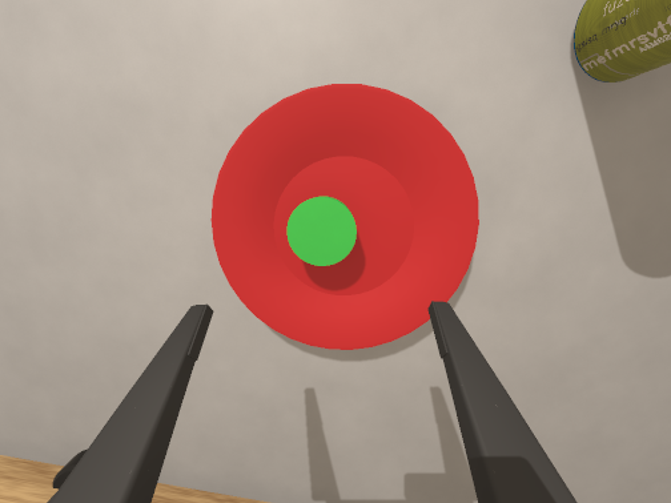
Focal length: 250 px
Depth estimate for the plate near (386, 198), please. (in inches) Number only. 7.9
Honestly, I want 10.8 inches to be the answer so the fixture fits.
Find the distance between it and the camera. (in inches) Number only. 7.9
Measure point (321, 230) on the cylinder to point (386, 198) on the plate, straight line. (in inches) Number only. 2.4
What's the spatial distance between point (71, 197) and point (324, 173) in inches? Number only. 8.4
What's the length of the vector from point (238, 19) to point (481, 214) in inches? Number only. 9.2
